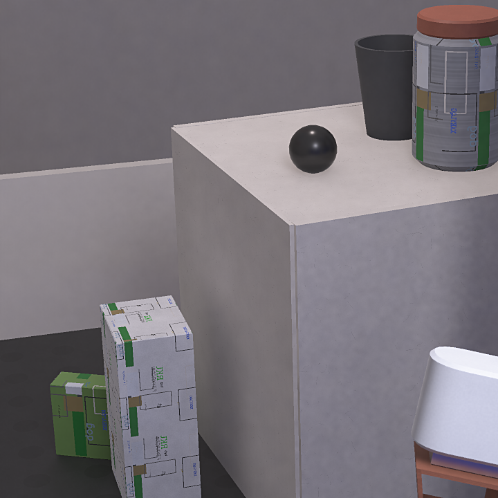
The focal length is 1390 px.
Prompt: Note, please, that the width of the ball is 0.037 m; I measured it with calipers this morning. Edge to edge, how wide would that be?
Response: 0.037 m.

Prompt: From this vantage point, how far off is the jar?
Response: 1.064 m.

